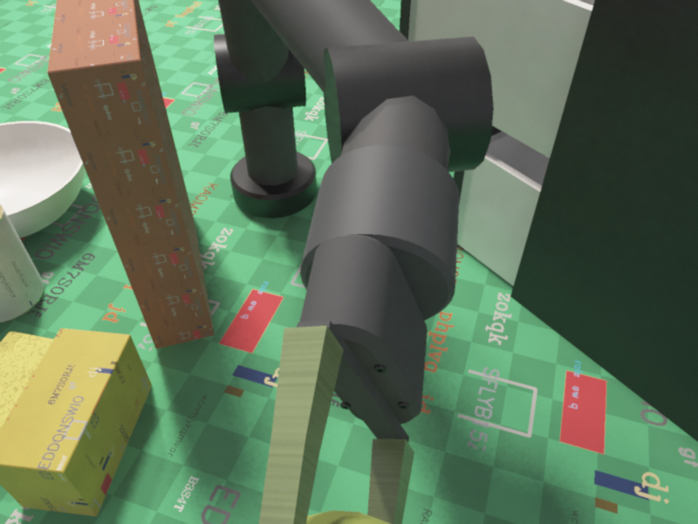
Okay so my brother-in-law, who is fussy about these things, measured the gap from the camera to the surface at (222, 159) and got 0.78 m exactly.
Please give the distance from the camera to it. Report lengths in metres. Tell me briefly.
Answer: The surface at (222, 159) sits 0.78 m from the camera.
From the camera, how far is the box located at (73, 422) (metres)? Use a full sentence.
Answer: The scene depth at the box located at (73, 422) is 0.42 m.
